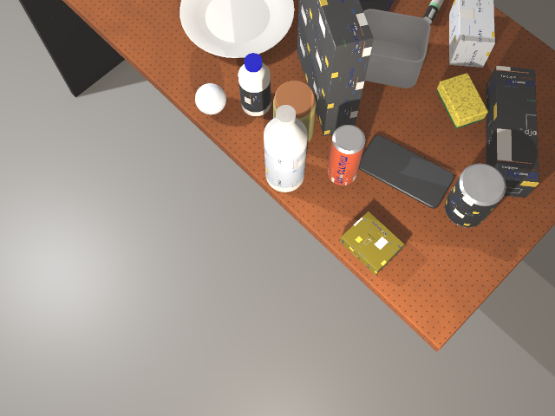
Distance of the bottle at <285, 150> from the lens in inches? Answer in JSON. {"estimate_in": 39.8}
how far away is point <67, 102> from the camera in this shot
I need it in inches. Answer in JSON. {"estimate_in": 81}
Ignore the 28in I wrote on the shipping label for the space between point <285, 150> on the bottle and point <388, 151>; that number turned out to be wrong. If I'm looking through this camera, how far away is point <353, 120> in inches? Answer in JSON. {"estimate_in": 46}
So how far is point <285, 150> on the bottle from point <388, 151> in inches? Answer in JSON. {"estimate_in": 9.8}
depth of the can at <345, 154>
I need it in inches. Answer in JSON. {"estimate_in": 41.1}
